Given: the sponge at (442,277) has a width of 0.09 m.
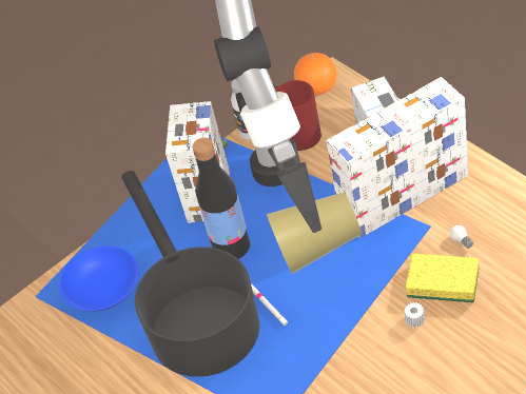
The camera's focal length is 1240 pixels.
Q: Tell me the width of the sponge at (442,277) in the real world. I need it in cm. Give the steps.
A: Physical size ≈ 9.0 cm, as given
Answer: 9.0 cm
